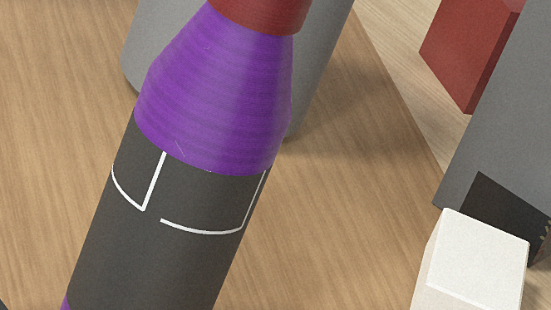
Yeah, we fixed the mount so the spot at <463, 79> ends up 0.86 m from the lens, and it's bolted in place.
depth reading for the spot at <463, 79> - 0.86 m.
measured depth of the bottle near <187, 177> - 0.552 m.
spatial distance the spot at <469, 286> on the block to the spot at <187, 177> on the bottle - 0.164 m.
